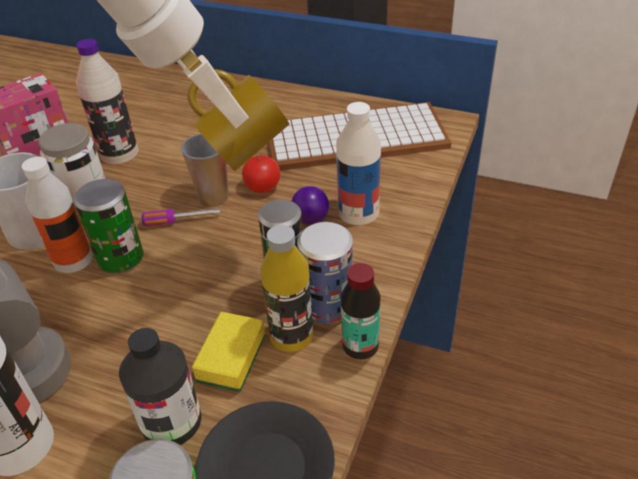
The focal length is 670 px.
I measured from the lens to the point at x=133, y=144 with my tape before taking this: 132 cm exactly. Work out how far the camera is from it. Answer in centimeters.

132 cm

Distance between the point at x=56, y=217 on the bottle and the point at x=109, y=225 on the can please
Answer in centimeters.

around 8 cm

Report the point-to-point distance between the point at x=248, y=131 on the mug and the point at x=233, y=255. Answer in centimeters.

around 28 cm

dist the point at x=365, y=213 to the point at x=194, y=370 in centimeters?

around 40 cm

